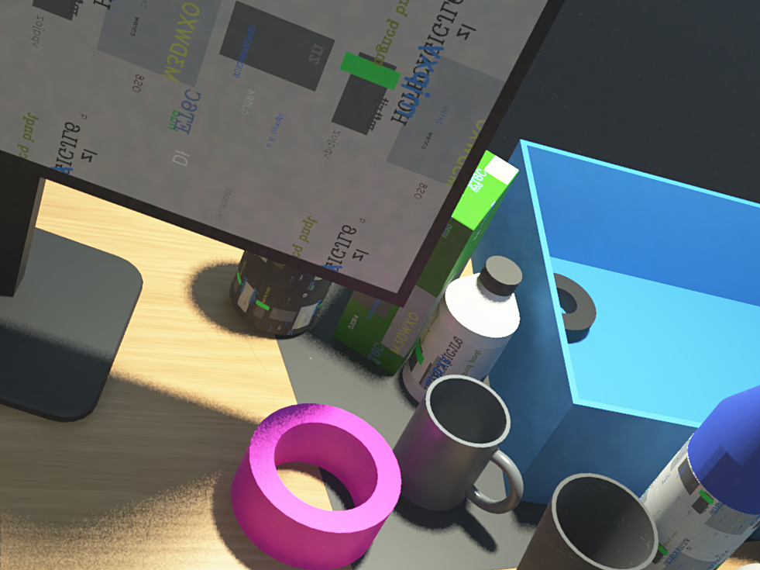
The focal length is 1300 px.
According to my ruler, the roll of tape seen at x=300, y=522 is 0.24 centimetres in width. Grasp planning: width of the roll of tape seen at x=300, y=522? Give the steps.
0.24 centimetres can't be right, so I'll go by the picture.
Depth ≈ 88.5 cm
Opposite edges: (247, 447), (380, 527)
Size in pixels = √((380 - 247)² + (527 - 447)²) = 155 px
Real size = depth · size in pixels / focal length = 88.5 · 155 / 1300 = 10.6 cm
